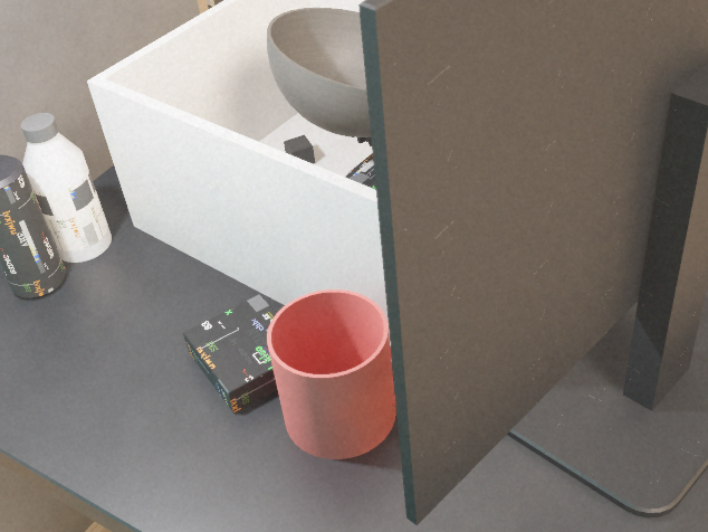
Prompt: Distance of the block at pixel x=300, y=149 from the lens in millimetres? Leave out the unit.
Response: 973

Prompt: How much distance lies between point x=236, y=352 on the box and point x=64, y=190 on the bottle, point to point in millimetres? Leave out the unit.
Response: 240

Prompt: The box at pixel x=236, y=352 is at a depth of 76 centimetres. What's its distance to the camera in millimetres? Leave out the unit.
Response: 760

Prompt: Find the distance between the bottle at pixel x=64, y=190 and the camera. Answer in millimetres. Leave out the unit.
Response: 851

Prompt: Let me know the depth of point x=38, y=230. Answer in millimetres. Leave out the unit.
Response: 834

